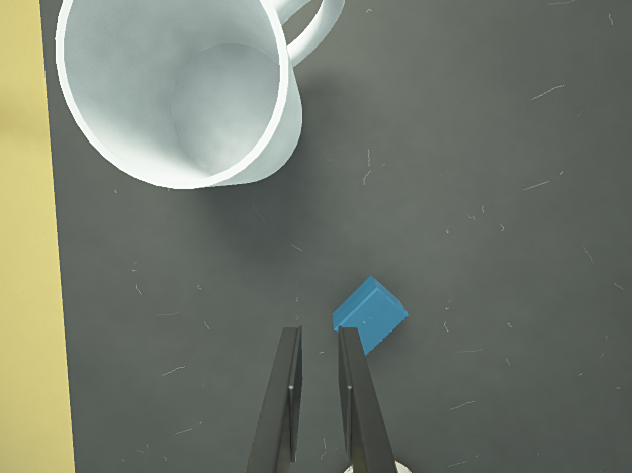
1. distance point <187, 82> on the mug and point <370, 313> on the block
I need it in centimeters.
18.5 cm
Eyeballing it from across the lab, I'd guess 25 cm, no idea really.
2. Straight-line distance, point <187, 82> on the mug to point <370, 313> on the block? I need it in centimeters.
18.5 cm
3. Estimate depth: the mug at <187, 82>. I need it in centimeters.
17.7 cm
